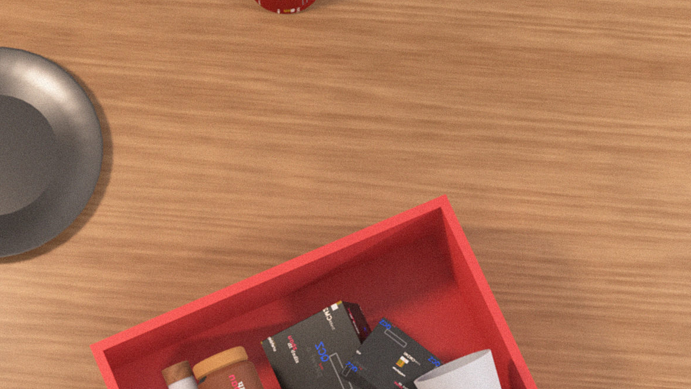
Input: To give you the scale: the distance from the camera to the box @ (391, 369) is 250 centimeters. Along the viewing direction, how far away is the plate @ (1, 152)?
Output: 268 centimeters.
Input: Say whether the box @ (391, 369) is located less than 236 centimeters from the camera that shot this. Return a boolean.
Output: False
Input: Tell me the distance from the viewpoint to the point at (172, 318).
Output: 249 centimeters.
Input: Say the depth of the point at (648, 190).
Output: 270 centimeters.
